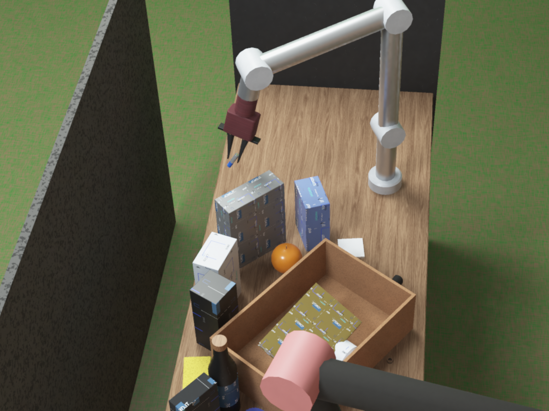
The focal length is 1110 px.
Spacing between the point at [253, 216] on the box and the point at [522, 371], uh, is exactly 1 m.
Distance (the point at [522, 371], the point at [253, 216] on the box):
1 m.
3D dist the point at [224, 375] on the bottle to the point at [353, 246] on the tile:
0.54 m.
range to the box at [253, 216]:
2.42 m.
